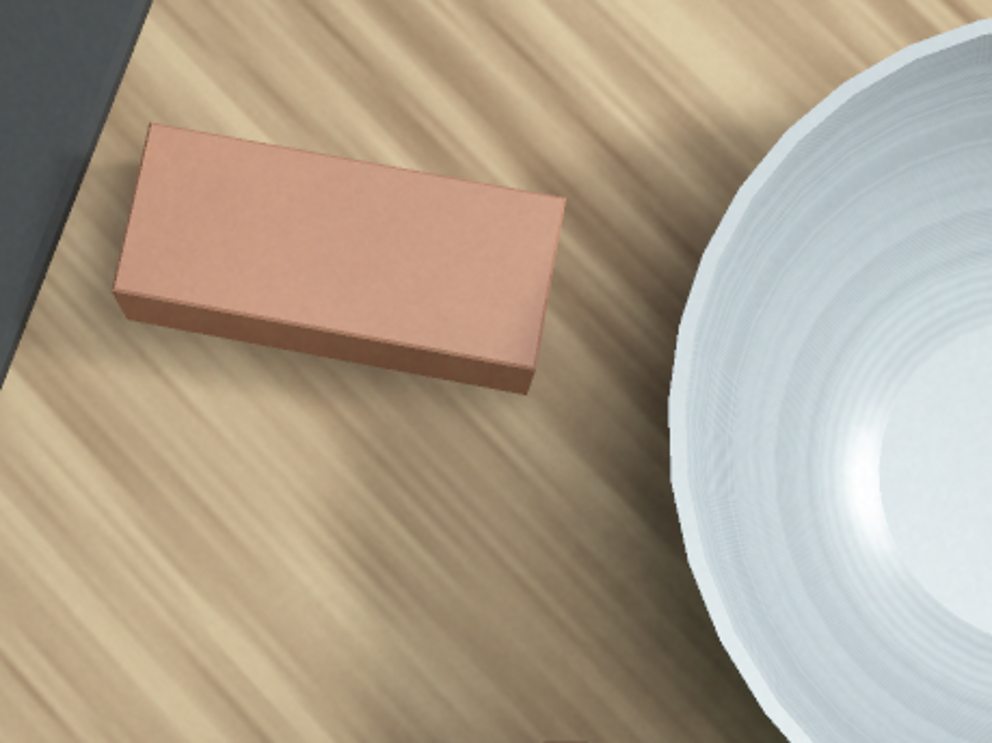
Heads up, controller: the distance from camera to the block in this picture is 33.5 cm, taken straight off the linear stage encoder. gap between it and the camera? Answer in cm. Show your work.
Depth = 33.5 cm (your figure)
So the depth is 33.5 cm.
